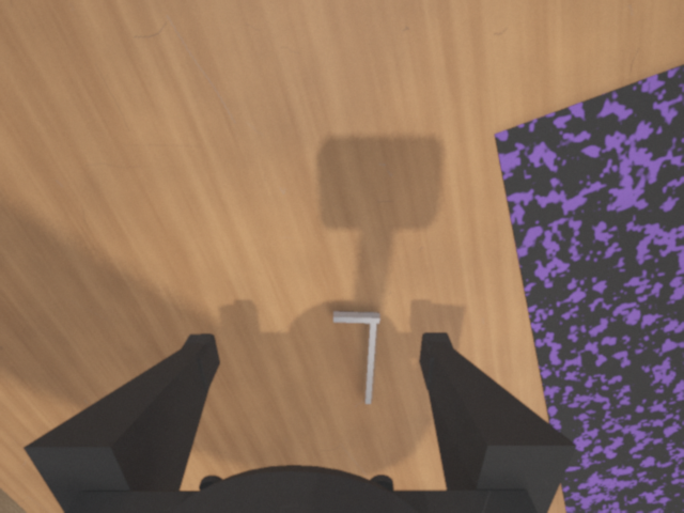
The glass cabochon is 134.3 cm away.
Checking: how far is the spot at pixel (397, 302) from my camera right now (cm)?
Roughly 17.5 cm.
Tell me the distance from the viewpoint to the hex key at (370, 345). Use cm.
Roughly 18 cm.
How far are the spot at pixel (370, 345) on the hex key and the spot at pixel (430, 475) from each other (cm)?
Roughly 11.8 cm.
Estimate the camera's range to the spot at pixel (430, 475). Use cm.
Roughly 23 cm.
